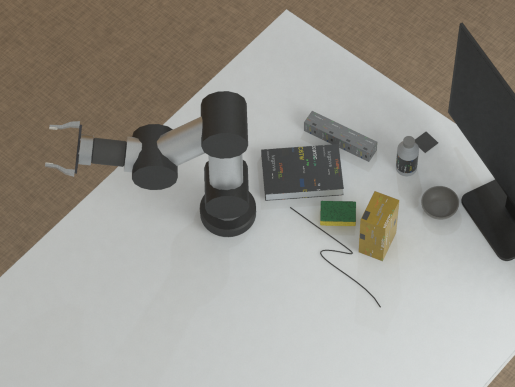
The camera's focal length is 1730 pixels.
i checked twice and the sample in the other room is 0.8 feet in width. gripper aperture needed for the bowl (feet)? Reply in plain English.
Around 0.3 feet across.
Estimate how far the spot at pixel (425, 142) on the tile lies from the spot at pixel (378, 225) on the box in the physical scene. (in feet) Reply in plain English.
Somewhere around 1.3 feet.
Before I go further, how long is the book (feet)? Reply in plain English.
0.7 feet, roughly.
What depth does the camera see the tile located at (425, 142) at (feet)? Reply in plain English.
That's 14.8 feet.
